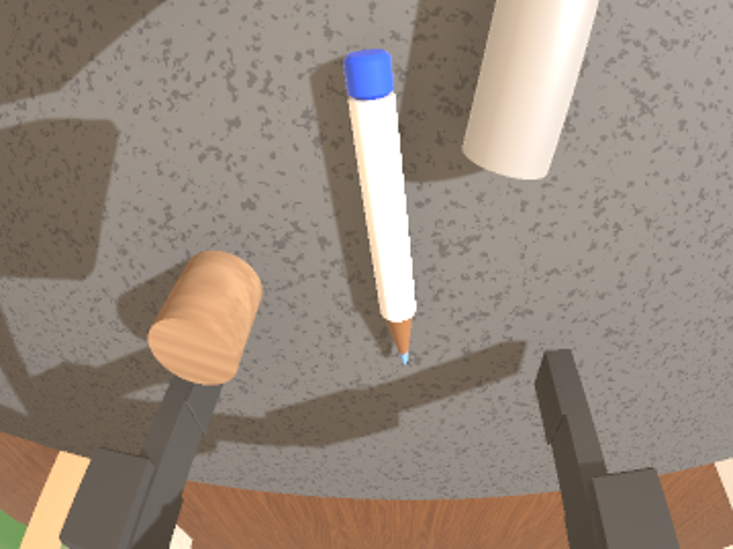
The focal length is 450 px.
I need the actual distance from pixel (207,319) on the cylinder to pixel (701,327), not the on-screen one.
around 0.156 m
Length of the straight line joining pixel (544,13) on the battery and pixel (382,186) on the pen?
around 0.047 m
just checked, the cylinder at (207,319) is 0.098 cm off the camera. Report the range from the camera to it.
Roughly 0.098 m. The 0.098 cm figure must have the wrong number or unit.
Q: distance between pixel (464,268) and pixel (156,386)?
around 0.126 m
